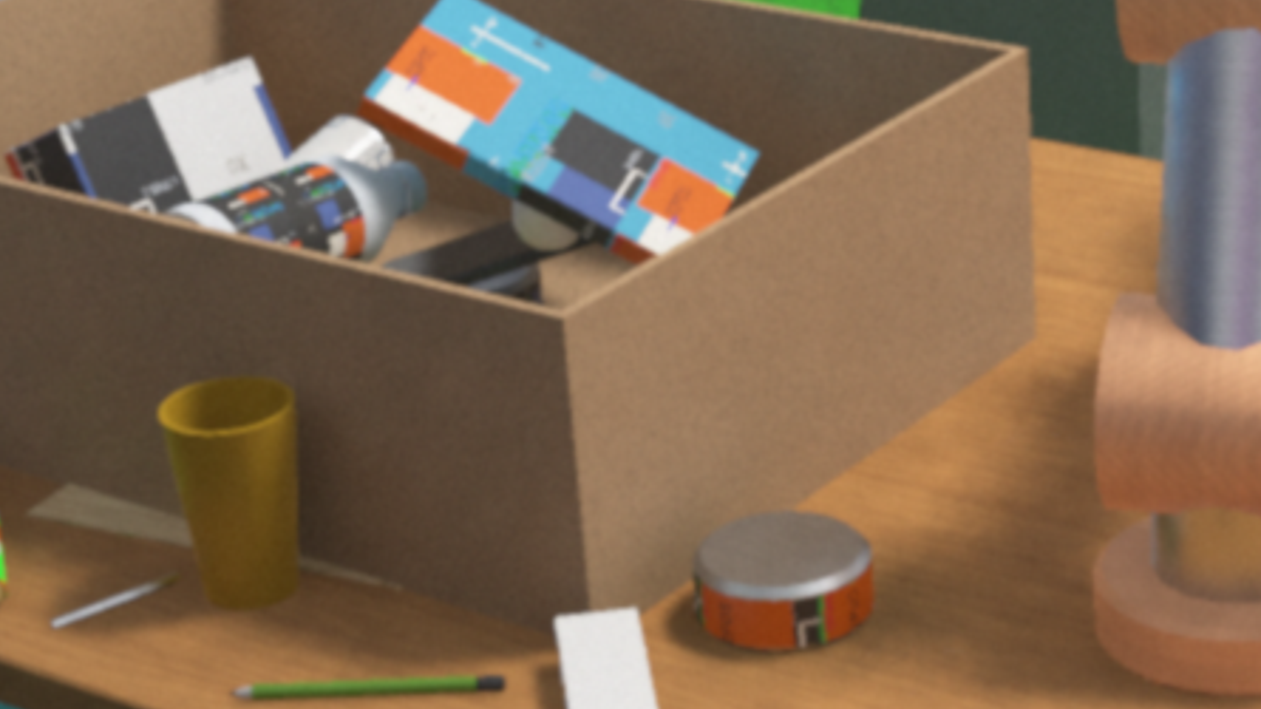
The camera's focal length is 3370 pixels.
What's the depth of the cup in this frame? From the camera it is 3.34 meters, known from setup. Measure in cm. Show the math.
Distance ≈ 334.0 cm (given)
There's nothing to calculate: the depth is 334.0 cm.
